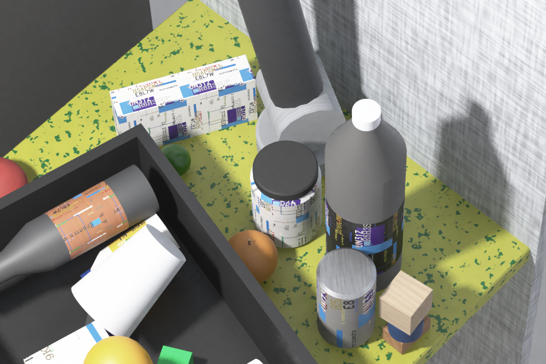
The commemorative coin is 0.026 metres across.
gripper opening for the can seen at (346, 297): 0.06 metres.
